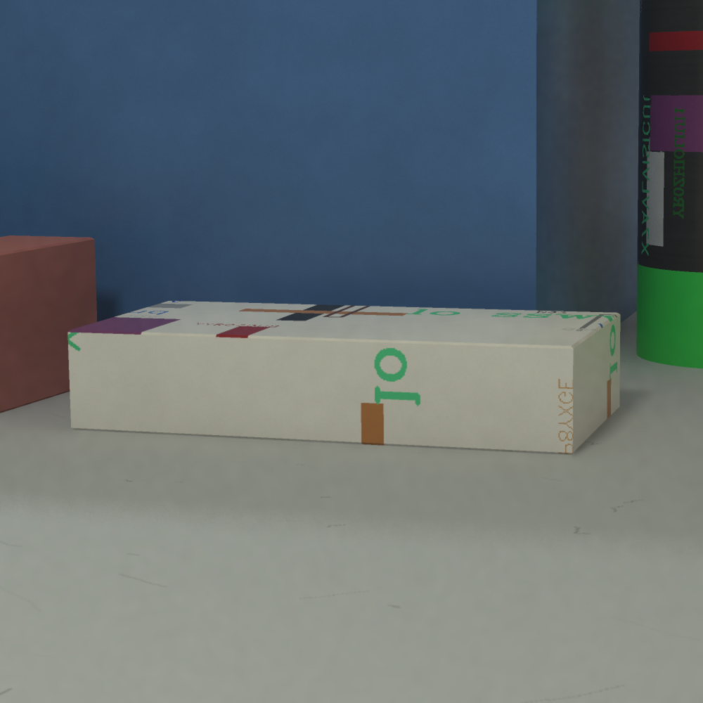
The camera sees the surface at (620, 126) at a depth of 0.9m.
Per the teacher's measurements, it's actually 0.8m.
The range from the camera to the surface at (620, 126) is 0.8m.
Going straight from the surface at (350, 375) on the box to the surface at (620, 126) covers 0.29m.
